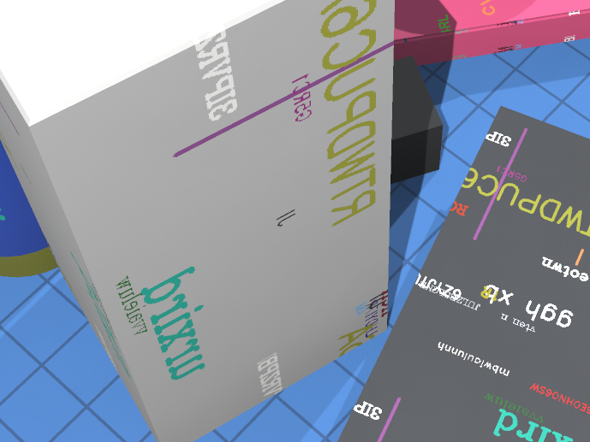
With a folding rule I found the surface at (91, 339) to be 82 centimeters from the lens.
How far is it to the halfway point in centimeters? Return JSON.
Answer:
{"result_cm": 41}
